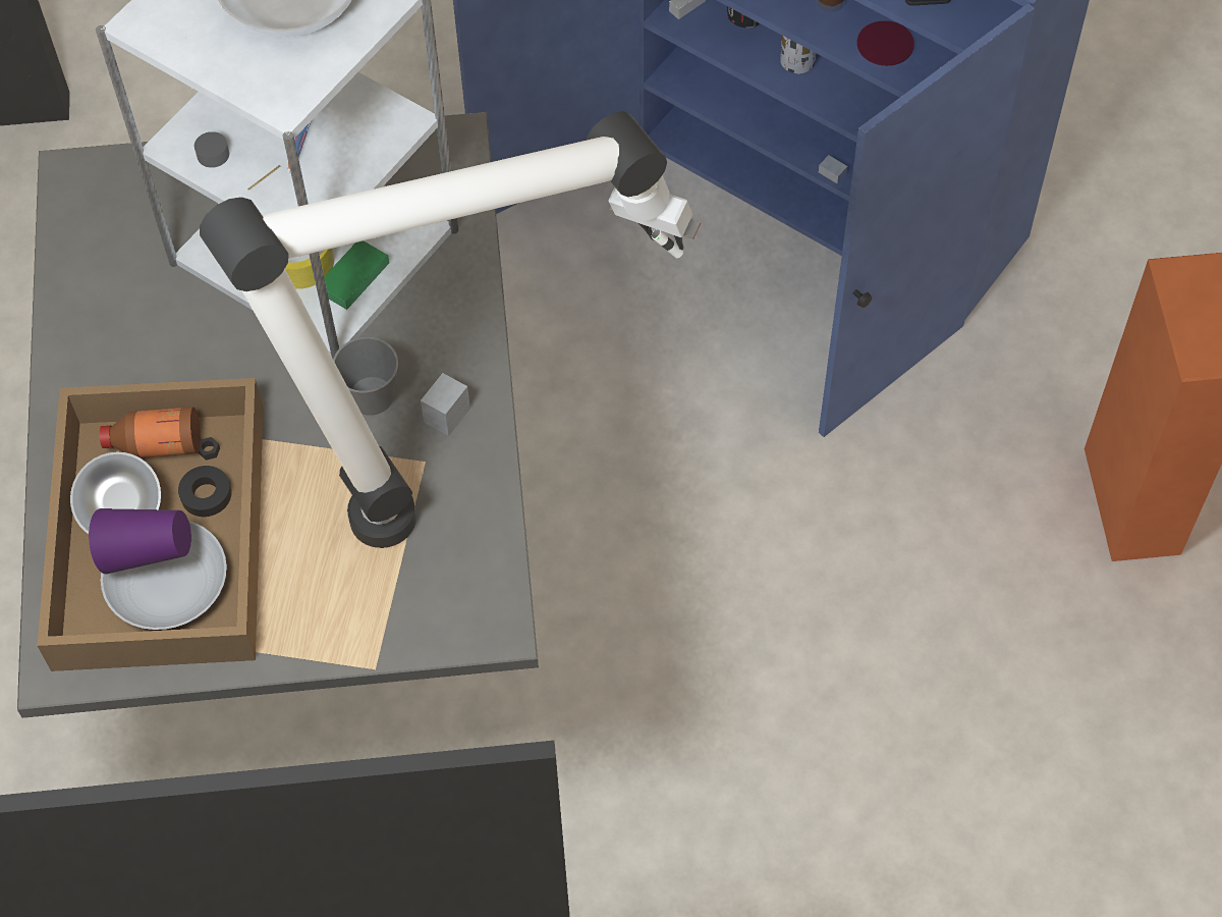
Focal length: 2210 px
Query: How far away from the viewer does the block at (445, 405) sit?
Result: 294 cm
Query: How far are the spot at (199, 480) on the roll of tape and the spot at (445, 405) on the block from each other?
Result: 34 cm
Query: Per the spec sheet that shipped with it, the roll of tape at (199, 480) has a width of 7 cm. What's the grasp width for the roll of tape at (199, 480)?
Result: 7 cm
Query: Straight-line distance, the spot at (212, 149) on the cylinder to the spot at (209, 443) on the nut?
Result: 42 cm
